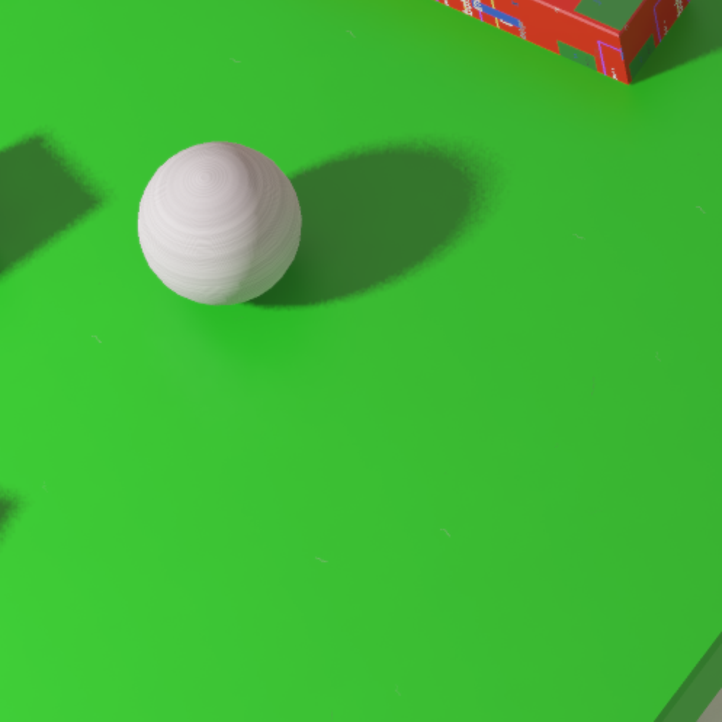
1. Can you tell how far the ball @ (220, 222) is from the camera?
Around 1.97m
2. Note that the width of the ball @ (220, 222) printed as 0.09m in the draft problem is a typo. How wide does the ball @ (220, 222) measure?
Around 0.06m
